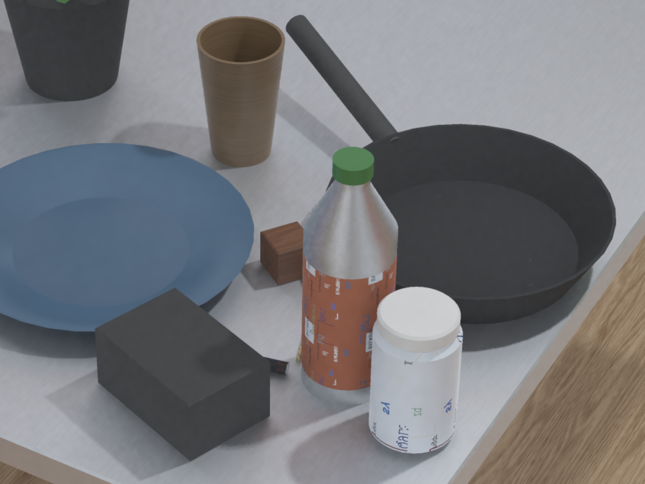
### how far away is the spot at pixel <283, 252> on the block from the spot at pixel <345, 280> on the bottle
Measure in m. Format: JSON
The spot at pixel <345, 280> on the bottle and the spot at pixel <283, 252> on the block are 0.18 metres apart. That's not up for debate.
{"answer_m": 0.18}

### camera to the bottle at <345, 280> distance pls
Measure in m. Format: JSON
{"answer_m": 1.63}

